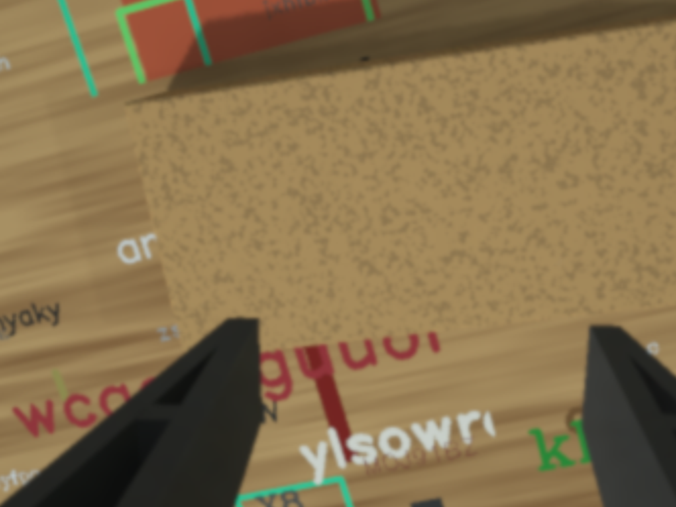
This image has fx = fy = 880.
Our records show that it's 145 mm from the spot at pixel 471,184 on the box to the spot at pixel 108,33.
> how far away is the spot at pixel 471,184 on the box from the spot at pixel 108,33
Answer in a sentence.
The Euclidean distance from the spot at pixel 471,184 on the box to the spot at pixel 108,33 measures 145 mm.
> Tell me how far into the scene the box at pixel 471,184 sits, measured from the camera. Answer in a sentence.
The camera is separated from the box at pixel 471,184 by 278 mm.
